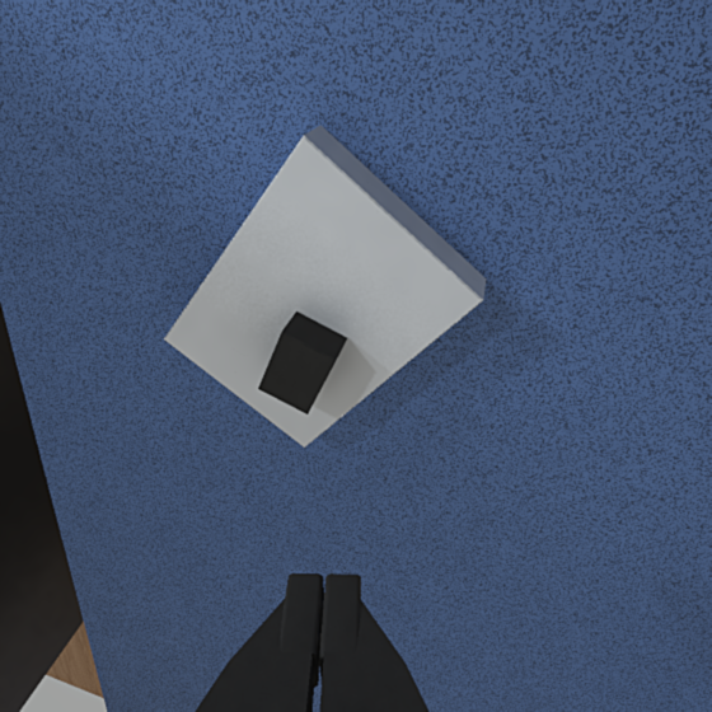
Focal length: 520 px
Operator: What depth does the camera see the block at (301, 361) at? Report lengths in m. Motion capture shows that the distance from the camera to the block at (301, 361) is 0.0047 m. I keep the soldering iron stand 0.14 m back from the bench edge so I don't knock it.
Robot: That 0.0047 m doesn't fit this picture. I'd estimate 0.28 m.
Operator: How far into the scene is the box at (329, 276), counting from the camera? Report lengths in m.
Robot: 0.27 m
